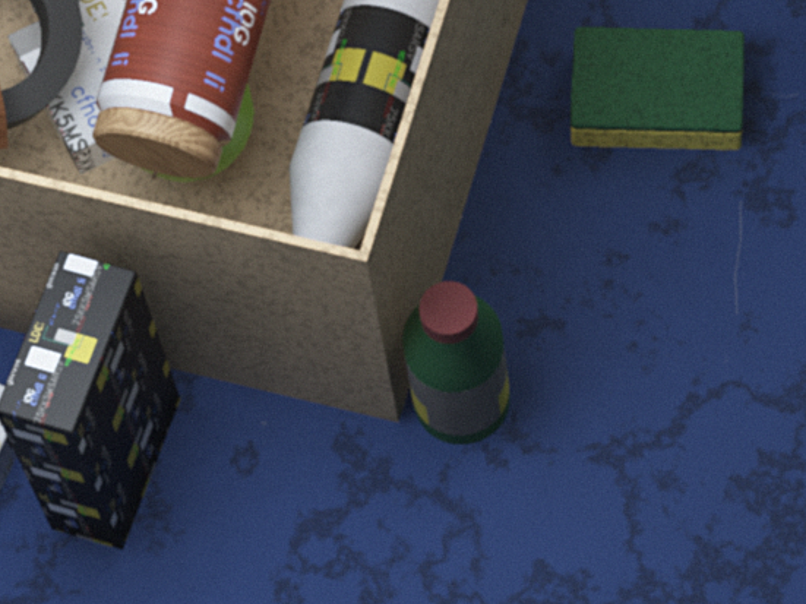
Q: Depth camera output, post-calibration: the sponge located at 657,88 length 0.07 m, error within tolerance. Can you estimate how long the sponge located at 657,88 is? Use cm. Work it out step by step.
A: True size = 7.0 cm (from the question)
No estimate is needed, so the answer is 7.0 cm.
